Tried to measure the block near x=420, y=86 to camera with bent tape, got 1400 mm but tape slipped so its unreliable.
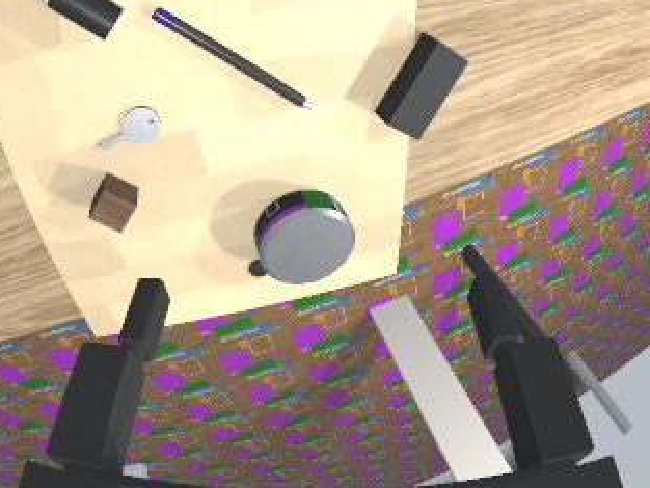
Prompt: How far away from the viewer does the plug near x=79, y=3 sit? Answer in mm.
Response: 204

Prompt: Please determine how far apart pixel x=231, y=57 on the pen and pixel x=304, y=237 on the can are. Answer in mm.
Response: 156

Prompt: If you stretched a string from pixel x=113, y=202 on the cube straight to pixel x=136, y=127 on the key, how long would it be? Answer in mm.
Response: 57

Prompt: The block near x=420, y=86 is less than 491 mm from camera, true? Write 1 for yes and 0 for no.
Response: 1

